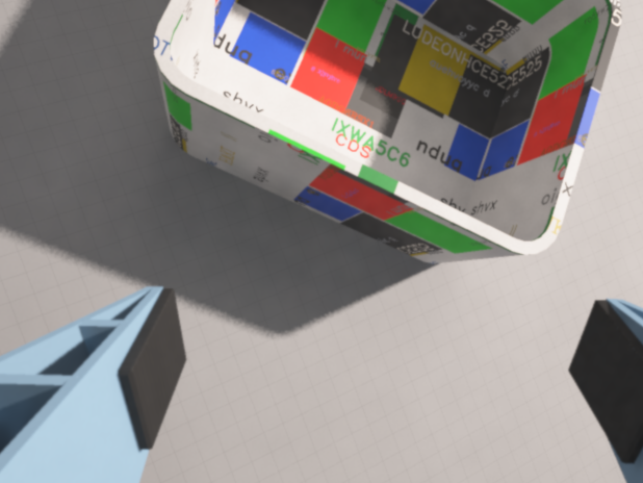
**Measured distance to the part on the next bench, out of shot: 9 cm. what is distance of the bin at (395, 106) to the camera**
23 cm, roughly.

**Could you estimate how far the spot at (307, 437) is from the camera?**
It's about 21 cm away.

